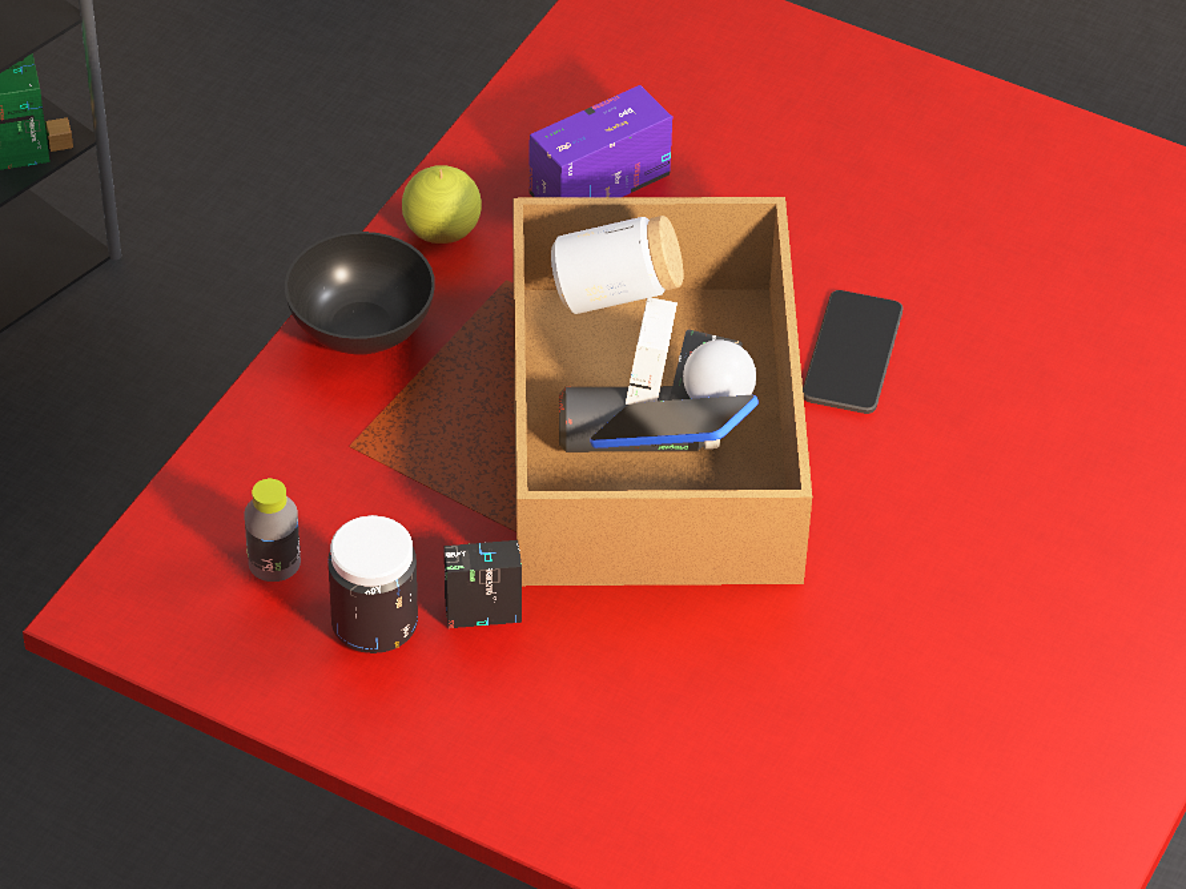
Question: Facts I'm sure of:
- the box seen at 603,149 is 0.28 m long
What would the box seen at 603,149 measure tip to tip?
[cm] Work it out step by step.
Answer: Physical size ~ 28.0 cm (given)
There's nothing to calculate: the length is 28.0 cm.
